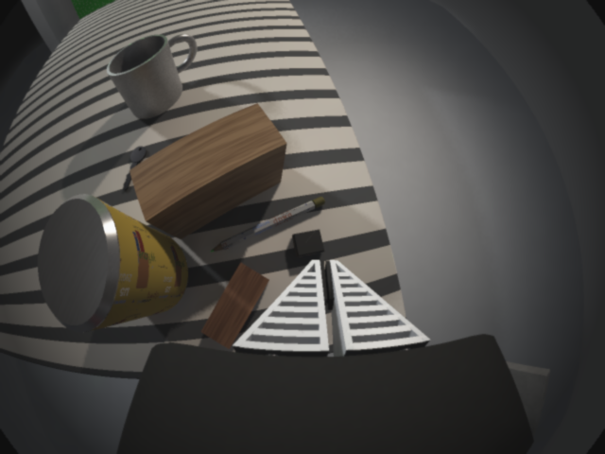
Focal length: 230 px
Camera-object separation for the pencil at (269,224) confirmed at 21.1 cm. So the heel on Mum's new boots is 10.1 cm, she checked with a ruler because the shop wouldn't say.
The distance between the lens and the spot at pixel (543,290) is 124.7 cm.
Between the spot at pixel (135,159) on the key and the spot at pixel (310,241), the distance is 22.5 cm.
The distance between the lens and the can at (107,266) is 8 cm.
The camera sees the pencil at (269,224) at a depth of 21.1 cm.
